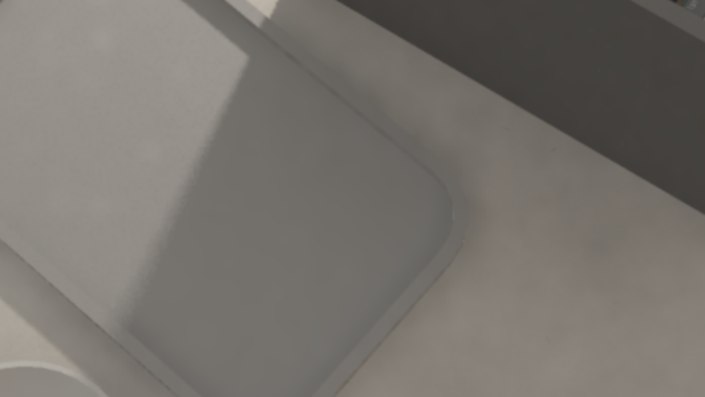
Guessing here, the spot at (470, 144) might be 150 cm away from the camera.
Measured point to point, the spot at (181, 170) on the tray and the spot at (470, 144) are 16 cm apart.
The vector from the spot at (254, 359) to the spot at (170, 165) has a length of 12 cm.
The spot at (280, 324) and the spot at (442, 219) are 11 cm apart.
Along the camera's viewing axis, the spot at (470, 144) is 111 cm out.
